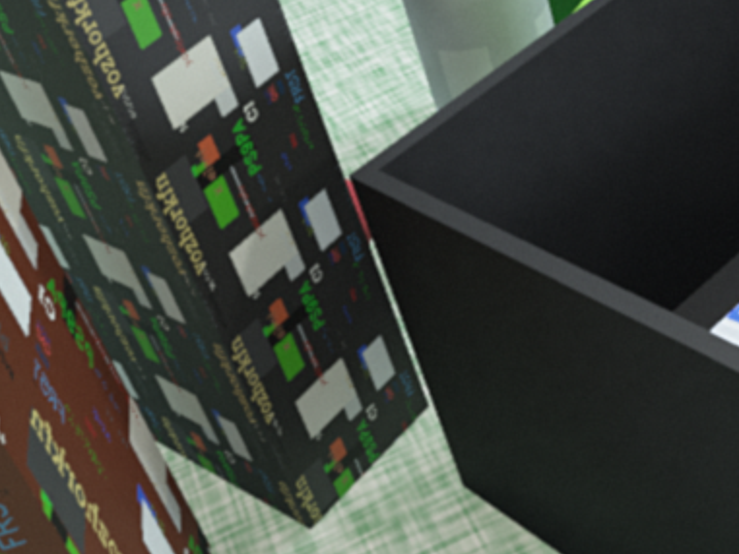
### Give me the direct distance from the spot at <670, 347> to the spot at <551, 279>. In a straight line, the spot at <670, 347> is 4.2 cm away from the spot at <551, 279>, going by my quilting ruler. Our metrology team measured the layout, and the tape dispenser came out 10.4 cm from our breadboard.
4.2 cm

